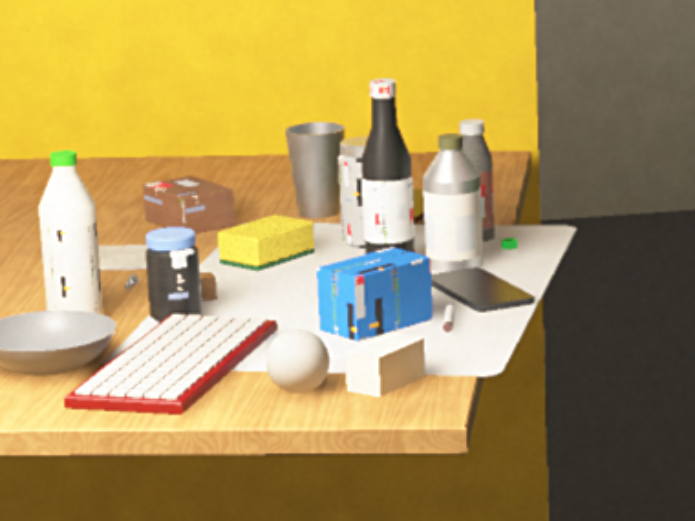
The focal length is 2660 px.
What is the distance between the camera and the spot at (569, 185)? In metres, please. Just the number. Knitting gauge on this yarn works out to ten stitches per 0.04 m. 6.71
